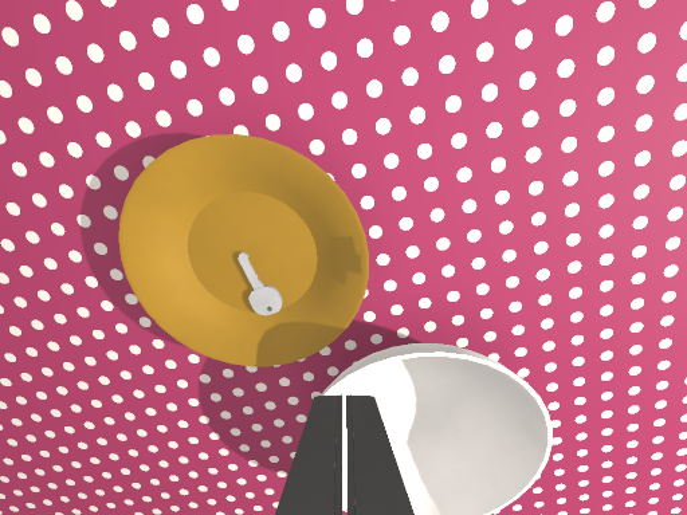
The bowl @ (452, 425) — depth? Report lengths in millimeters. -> 274 mm
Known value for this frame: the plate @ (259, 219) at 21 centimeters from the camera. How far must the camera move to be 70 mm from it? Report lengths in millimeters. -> 140 mm
